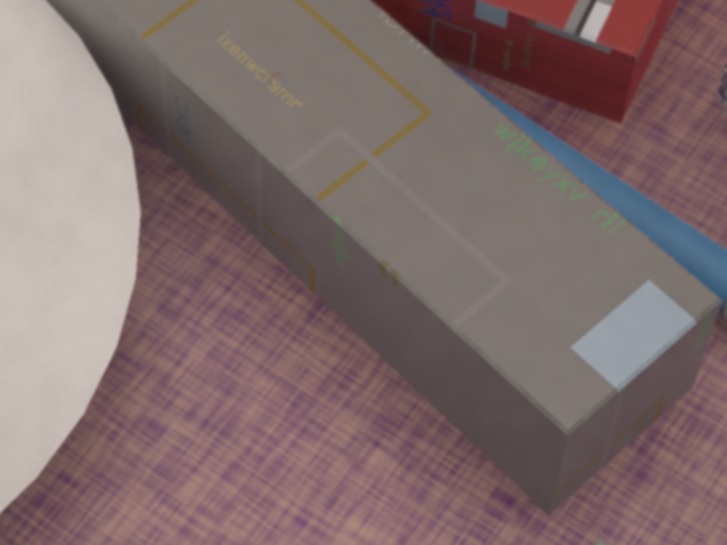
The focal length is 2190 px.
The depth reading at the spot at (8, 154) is 50.6 centimeters.
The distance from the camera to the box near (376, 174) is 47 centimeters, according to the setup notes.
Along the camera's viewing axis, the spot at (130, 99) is 51.4 centimeters out.
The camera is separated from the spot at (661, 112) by 52.9 centimeters.
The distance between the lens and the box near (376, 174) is 47 centimeters.
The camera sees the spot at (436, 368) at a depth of 47.2 centimeters.
